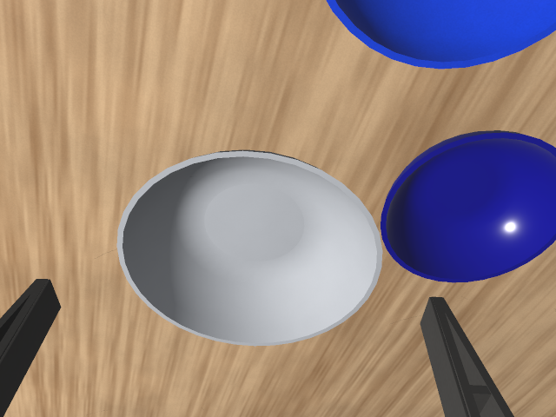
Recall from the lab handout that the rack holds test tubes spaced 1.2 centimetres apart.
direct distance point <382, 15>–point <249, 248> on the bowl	16 centimetres
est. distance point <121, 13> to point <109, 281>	18.6 centimetres
